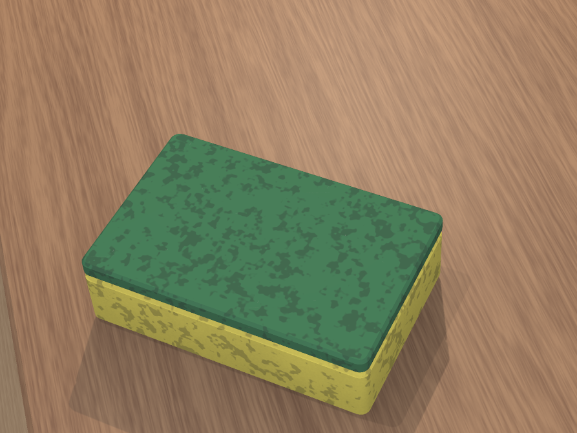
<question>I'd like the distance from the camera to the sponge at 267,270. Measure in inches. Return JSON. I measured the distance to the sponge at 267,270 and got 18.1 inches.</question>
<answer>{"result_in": 18.1}</answer>
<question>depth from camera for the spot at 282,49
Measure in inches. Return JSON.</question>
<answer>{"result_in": 22.9}</answer>
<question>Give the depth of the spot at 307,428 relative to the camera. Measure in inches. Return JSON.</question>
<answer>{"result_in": 17.9}</answer>
